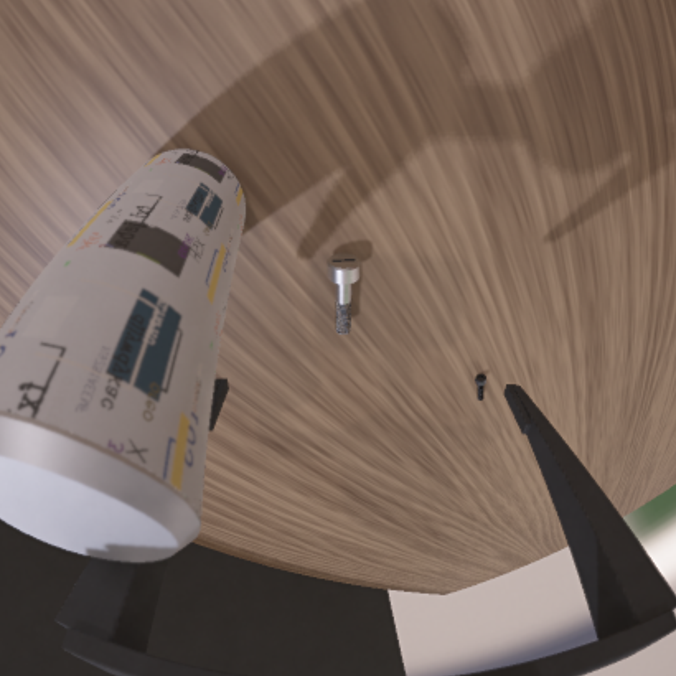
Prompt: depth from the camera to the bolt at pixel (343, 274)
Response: It's about 166 mm away.

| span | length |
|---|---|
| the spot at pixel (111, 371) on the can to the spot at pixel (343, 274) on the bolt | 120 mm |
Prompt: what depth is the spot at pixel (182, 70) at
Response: The camera is 109 mm from the spot at pixel (182, 70).

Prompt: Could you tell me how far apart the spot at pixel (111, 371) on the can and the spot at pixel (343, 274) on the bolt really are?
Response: 120 mm

